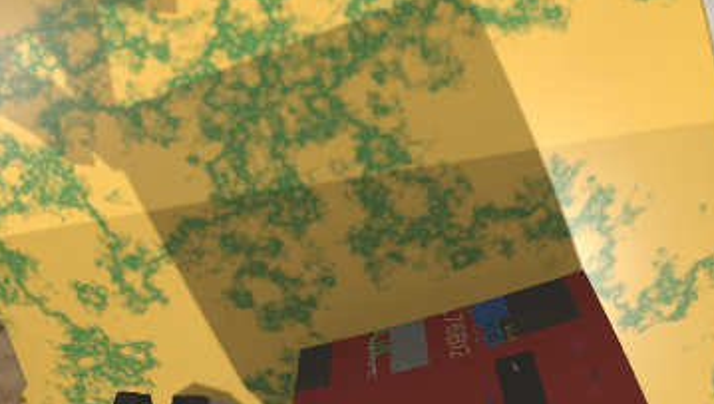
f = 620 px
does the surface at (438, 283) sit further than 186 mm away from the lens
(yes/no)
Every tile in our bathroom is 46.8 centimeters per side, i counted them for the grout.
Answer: no
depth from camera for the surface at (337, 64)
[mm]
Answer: Roughly 133 mm from the viewpoint.
